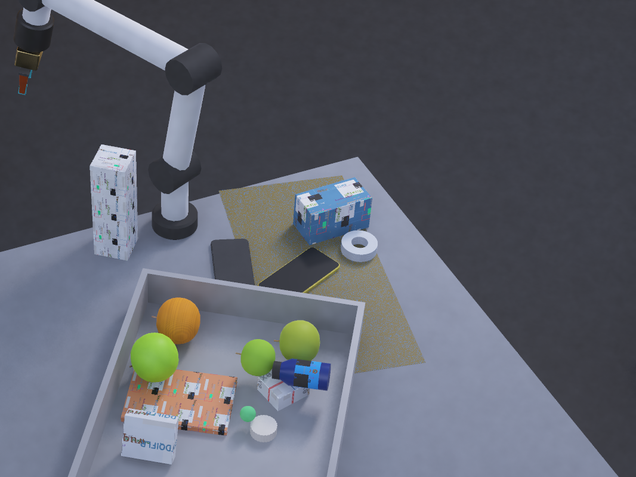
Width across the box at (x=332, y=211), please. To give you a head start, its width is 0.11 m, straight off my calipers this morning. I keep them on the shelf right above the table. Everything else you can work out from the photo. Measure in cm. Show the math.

True size ≈ 11.0 cm (your figure)
So the width is 11.0 cm.
